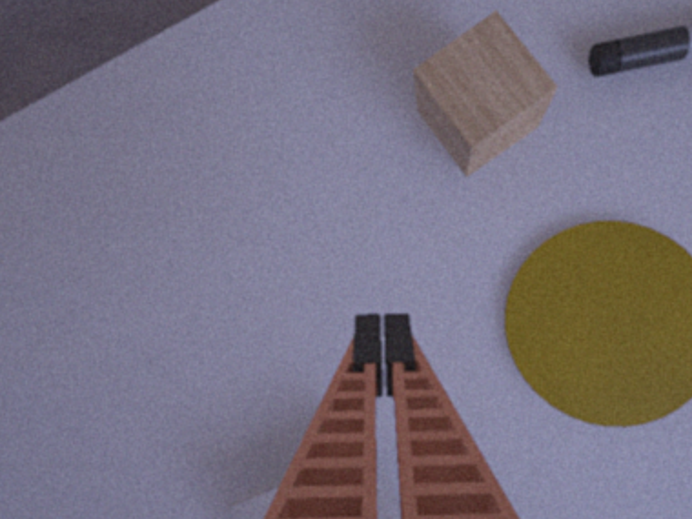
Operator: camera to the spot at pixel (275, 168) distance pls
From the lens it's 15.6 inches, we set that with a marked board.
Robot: 15.6 inches
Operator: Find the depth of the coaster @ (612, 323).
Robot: 12.9 inches
